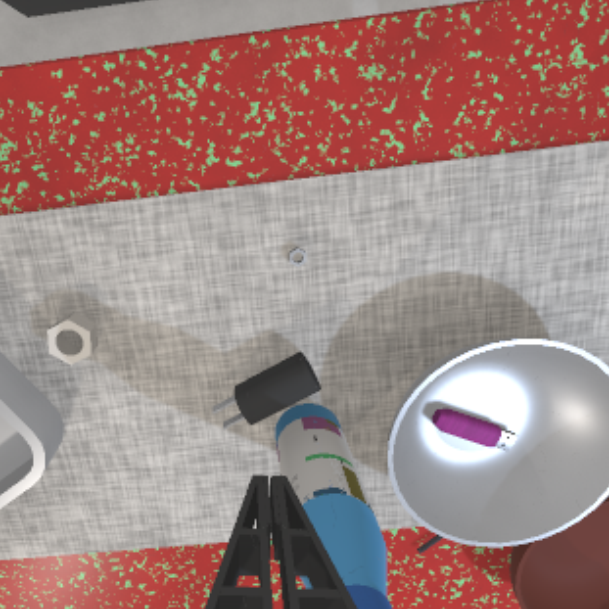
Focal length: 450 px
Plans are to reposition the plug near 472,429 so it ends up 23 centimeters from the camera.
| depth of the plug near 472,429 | 31 centimeters |
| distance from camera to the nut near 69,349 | 26 centimeters |
